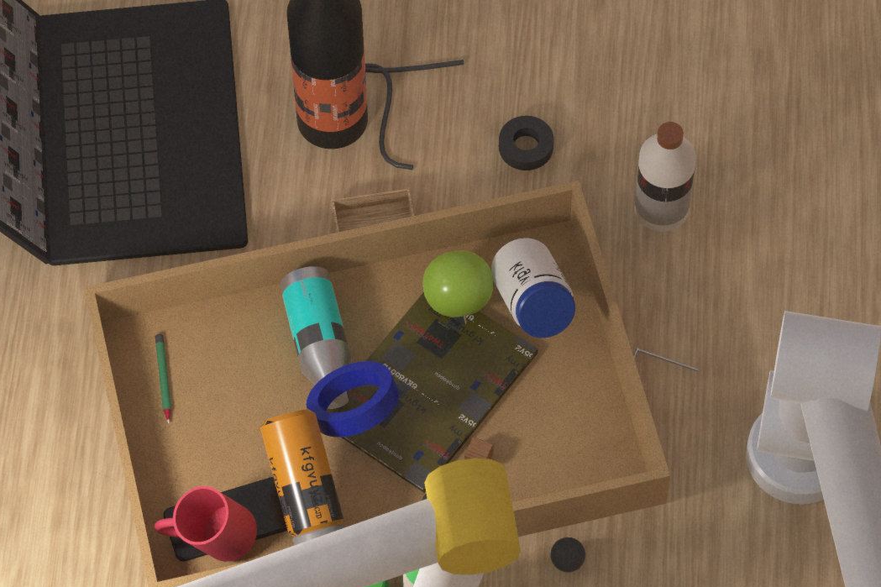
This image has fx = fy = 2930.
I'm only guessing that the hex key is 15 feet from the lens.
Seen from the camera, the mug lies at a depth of 11 feet.
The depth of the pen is 11 feet.
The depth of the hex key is 11 feet.
